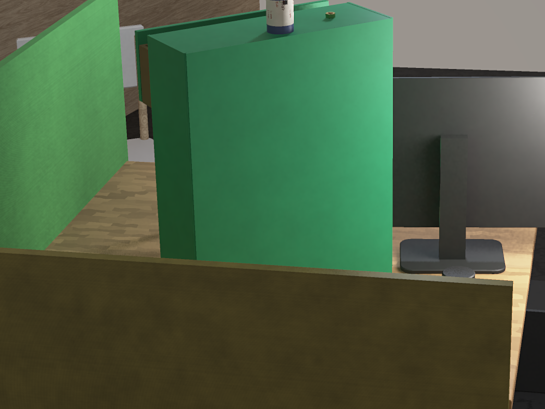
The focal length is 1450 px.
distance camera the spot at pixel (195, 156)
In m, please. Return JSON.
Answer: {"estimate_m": 2.57}
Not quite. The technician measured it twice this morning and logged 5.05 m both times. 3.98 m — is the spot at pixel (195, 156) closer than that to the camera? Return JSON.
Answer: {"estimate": false}
